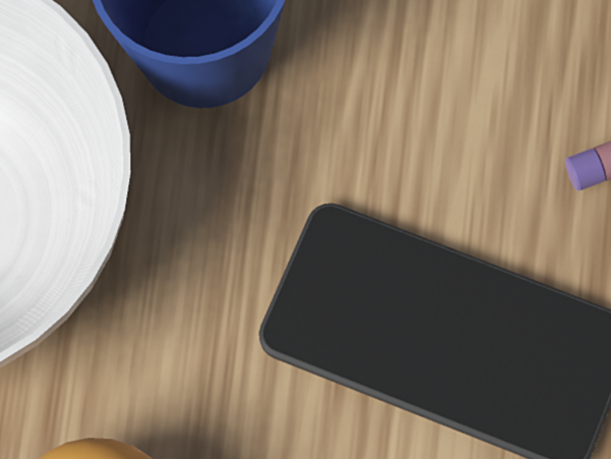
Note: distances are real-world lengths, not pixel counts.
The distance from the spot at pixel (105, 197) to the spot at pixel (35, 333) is 8.3 centimetres.
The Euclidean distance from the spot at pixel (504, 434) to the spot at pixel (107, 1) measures 25 centimetres.
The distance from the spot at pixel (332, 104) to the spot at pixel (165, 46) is 8 centimetres.
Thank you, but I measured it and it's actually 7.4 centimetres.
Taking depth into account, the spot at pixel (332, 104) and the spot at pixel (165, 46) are 7.4 centimetres apart.
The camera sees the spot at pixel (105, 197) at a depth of 108 centimetres.
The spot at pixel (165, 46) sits 113.3 centimetres from the camera.
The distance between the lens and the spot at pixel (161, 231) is 111.3 centimetres.
